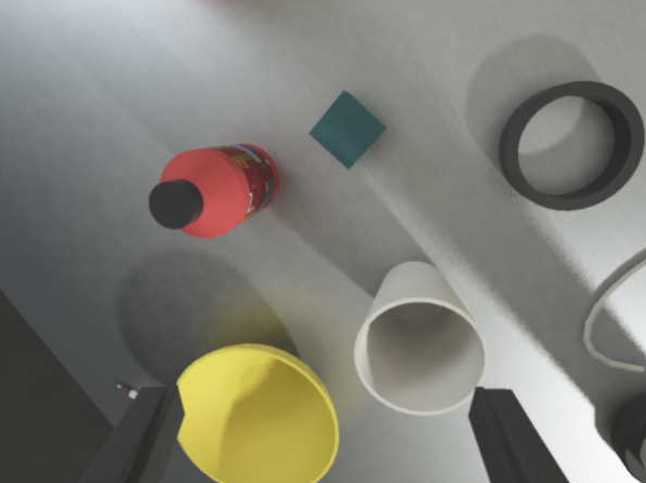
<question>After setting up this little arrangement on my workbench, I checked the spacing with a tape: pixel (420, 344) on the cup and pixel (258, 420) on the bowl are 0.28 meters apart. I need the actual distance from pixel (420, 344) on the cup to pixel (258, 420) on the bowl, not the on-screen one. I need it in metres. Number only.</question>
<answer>0.28</answer>
